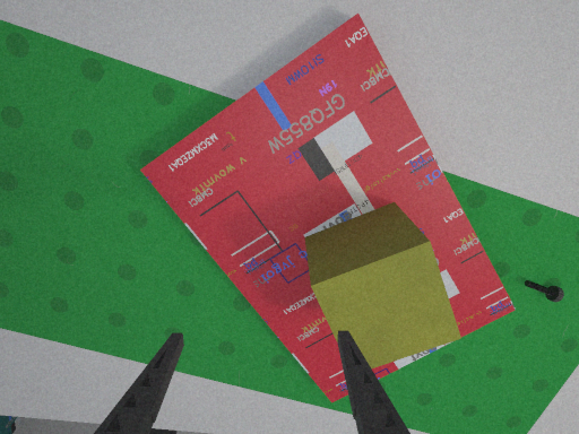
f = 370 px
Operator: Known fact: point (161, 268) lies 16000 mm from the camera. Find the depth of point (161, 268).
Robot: About 276 mm, going by the photo. Is 16000 mm a typo?
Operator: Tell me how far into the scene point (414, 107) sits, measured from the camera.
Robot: 239 mm
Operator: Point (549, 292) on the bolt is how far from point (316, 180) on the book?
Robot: 201 mm
